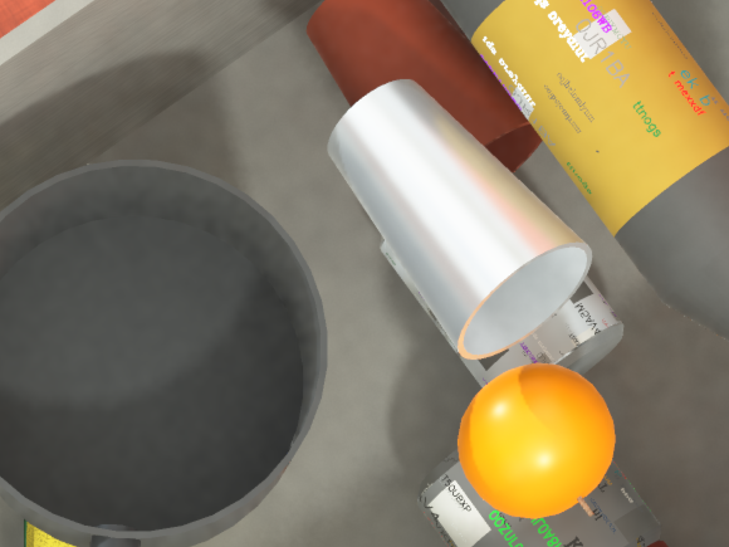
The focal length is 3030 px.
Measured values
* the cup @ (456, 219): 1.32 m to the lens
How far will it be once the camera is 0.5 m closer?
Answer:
It works out to 0.82 m.
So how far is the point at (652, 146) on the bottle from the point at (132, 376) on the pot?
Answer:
Straight line: 0.28 m.
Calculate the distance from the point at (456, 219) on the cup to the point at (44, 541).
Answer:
0.28 m
